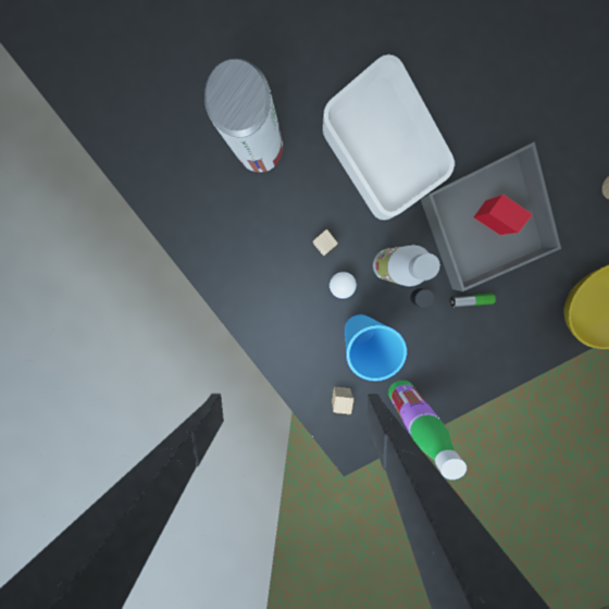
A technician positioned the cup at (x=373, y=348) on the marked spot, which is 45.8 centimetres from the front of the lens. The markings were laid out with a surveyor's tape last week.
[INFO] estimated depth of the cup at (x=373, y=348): 45.8 centimetres
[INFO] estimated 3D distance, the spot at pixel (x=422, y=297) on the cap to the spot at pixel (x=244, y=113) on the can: 43.8 centimetres
